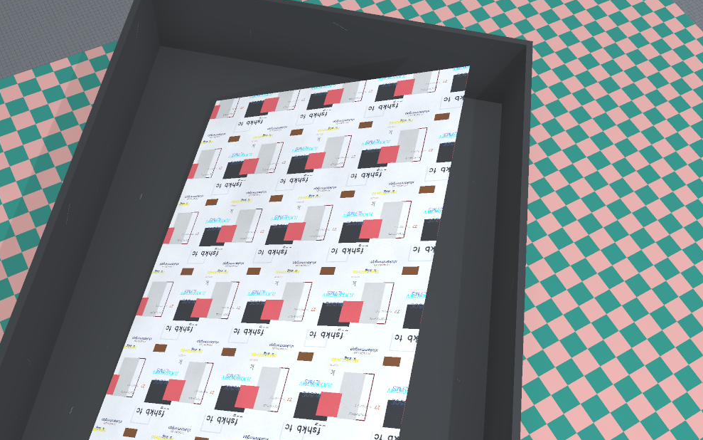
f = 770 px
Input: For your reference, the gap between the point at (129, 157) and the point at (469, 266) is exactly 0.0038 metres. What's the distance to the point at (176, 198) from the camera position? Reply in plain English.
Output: It's 0.577 metres away.
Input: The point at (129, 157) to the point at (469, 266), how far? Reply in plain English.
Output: About 0.27 metres, going by the photo. Is 0.0038 metres a typo?
